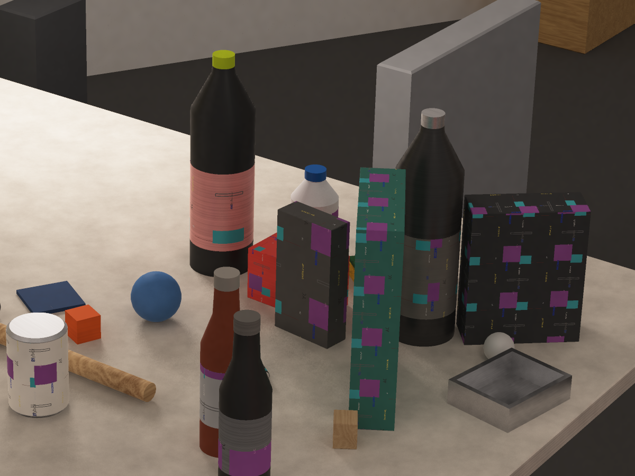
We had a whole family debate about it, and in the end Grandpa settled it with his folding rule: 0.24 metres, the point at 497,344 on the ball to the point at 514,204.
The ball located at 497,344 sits 3.79 metres from the camera.
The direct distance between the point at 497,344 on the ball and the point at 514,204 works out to 0.24 metres.
